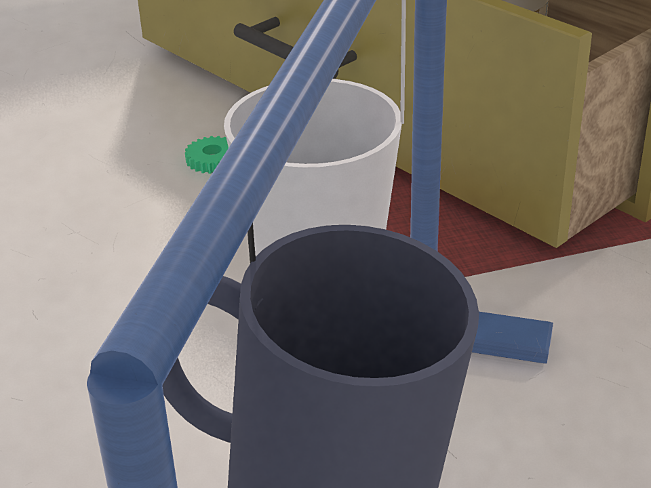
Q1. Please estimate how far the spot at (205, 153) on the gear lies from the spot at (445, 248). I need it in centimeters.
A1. 22.2 cm

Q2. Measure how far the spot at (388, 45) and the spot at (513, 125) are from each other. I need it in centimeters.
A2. 11.5 cm

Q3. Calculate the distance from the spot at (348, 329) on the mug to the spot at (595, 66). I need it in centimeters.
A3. 39.2 cm

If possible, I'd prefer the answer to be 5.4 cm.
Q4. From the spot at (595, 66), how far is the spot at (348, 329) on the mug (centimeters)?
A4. 39.2 cm

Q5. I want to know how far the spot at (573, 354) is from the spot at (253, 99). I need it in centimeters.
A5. 26.4 cm

